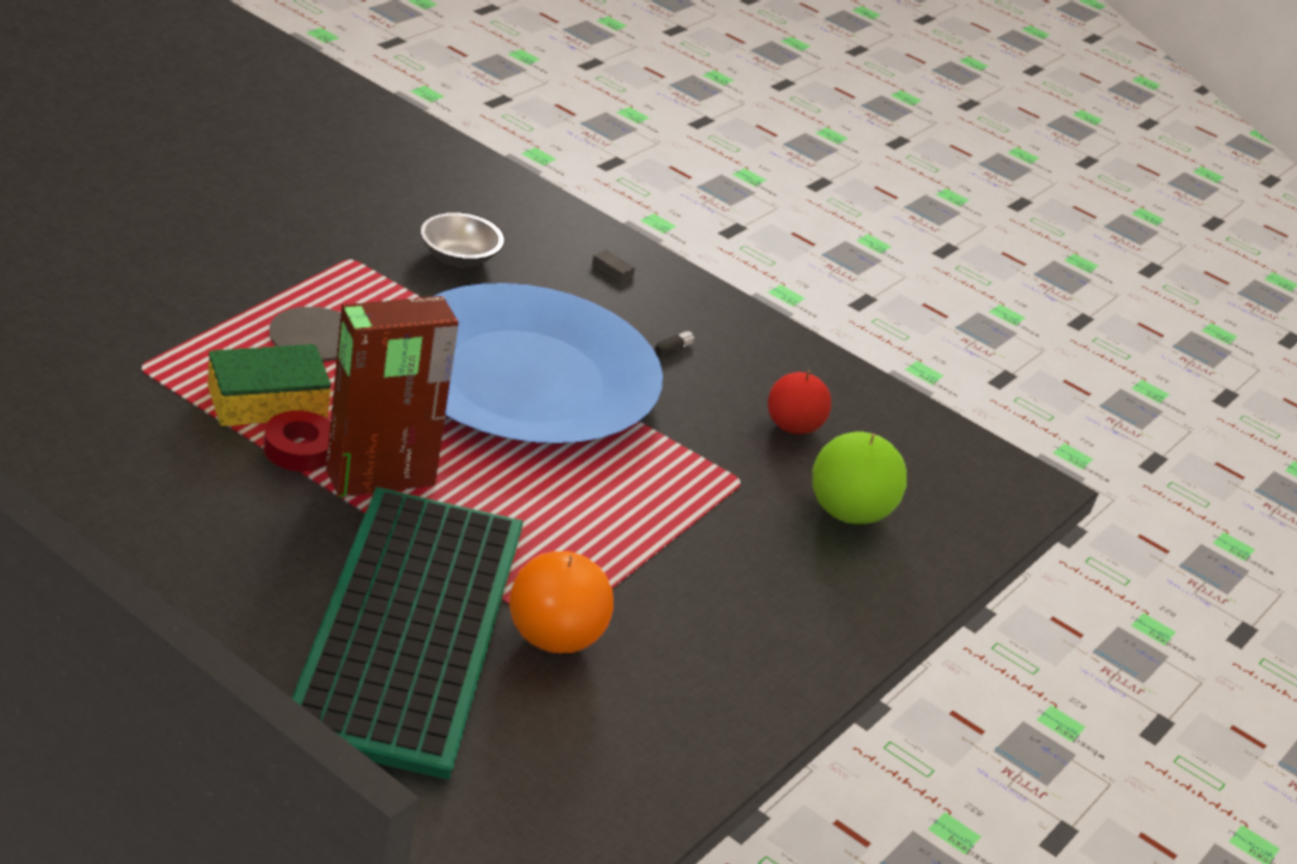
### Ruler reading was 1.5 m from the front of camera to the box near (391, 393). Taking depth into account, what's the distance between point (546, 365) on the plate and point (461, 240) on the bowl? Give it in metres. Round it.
0.2

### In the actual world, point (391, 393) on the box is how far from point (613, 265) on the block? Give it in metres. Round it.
0.5

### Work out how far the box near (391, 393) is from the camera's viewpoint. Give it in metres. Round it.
1.5

